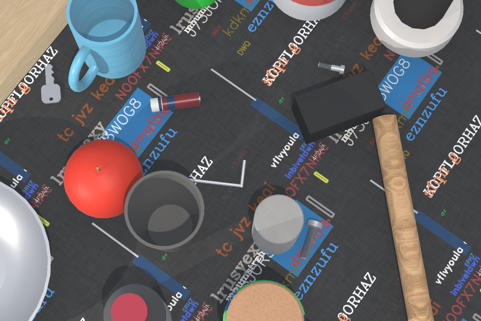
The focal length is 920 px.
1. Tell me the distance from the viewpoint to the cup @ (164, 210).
36.5 inches
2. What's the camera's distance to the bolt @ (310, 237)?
36.1 inches
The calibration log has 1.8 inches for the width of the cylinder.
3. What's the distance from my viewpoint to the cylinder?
33.9 inches
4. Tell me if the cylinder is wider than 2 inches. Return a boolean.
false
